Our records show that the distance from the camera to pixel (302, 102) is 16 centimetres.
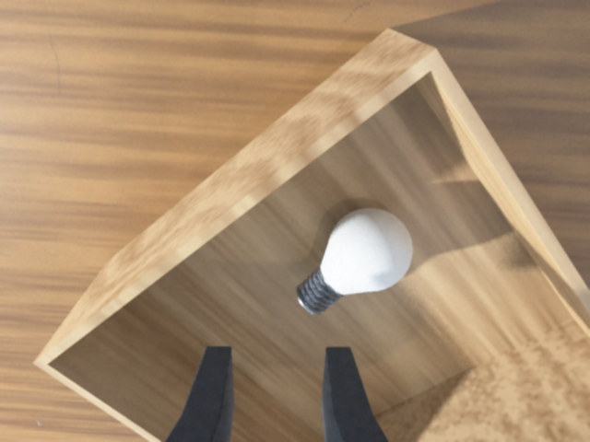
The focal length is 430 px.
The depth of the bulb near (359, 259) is 15.8 centimetres.
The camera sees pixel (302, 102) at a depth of 16 centimetres.
